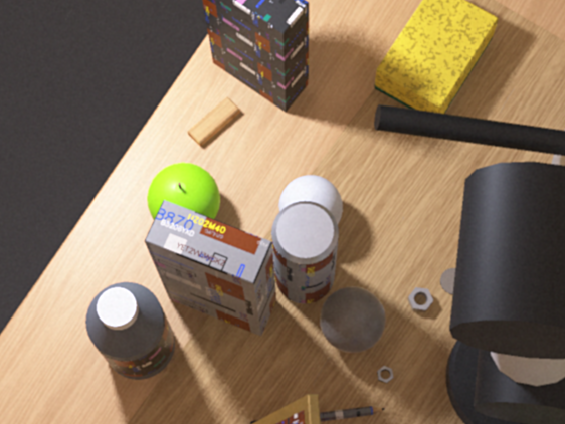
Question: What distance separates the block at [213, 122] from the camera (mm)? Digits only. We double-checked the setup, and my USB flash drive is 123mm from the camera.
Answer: 1068

